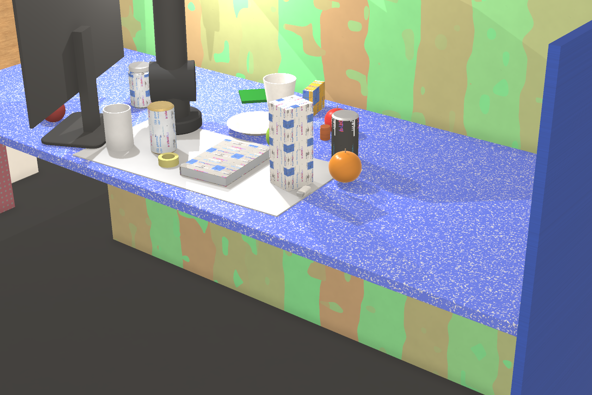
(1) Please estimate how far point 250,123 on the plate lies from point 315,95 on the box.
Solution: approximately 0.7 ft
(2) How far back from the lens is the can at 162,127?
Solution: approximately 7.9 ft
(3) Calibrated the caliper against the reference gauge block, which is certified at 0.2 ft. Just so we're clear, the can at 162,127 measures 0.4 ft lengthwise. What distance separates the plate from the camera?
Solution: approximately 8.1 ft
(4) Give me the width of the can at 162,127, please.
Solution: approximately 0.2 ft
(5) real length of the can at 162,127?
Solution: 0.4 ft
